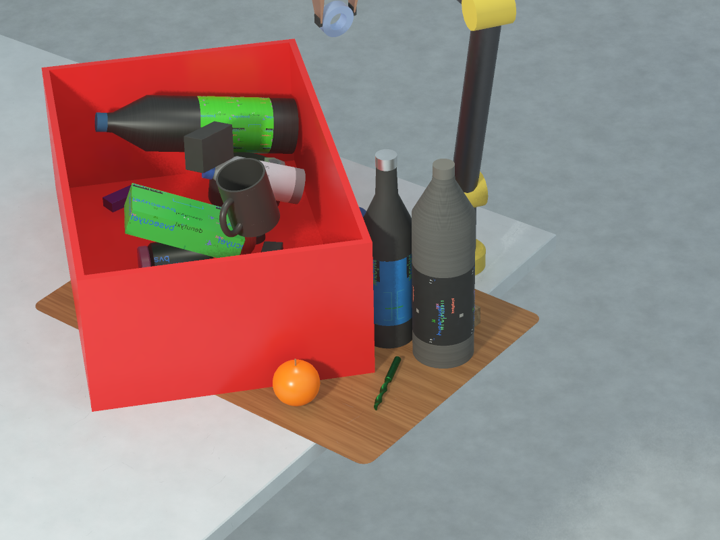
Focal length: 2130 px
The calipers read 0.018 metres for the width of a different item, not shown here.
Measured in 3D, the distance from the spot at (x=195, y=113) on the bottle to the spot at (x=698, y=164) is 2.1 metres.
